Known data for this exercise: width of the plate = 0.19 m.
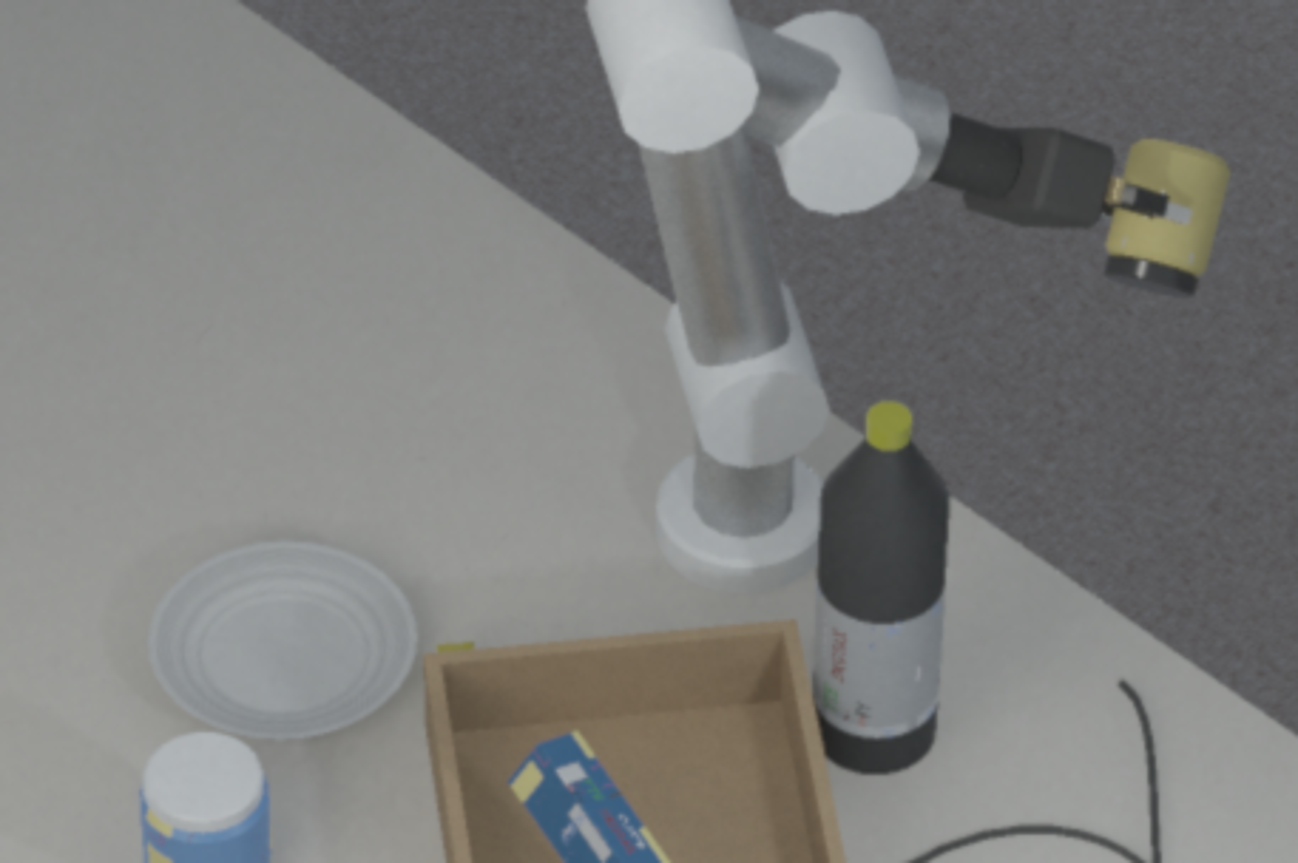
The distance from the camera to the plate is 4.91 m.
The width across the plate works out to 0.19 m.
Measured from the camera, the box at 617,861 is 4.63 m away.
